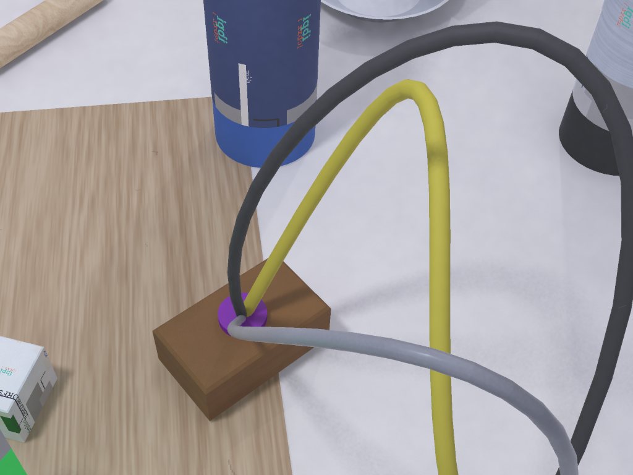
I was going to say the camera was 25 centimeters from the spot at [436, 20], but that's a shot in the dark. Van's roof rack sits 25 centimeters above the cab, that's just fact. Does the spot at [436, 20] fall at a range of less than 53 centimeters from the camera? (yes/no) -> No
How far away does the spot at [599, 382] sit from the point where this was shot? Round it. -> ~30 centimeters
